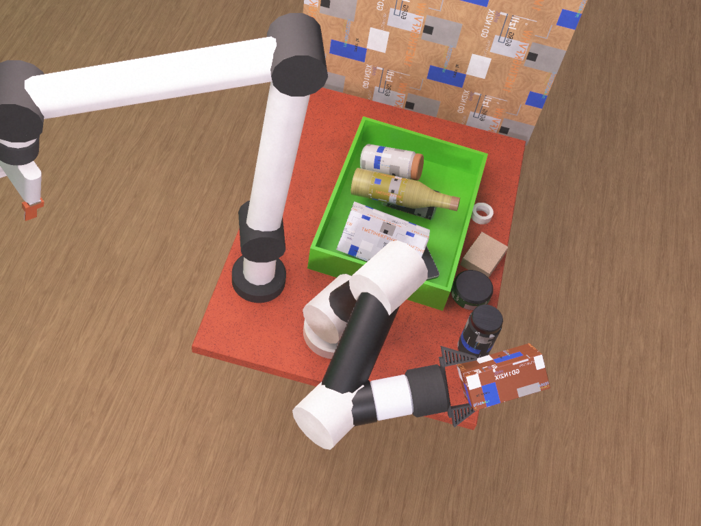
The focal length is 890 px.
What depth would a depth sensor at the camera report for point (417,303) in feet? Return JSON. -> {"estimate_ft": 6.2}
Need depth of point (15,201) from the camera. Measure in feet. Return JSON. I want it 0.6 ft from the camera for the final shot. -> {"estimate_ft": 9.8}
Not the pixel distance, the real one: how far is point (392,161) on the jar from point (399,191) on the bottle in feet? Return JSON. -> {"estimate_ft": 0.3}
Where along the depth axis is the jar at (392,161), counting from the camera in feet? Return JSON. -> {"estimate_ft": 6.4}
